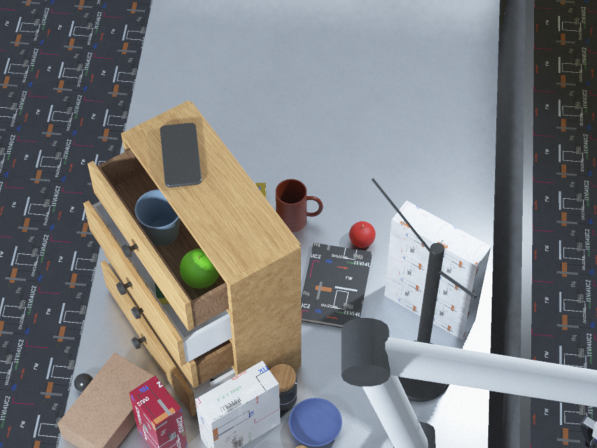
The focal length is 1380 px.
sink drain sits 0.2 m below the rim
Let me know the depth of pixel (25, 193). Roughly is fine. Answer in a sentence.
Measured from the camera, pixel (25, 193) is 4.3 m away.

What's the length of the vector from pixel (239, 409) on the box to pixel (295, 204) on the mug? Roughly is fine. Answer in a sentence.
From pixel (239, 409) on the box to pixel (295, 204) on the mug it is 0.5 m.

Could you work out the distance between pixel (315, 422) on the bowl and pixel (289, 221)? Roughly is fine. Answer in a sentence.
A straight line from pixel (315, 422) on the bowl to pixel (289, 221) would be 0.5 m long.

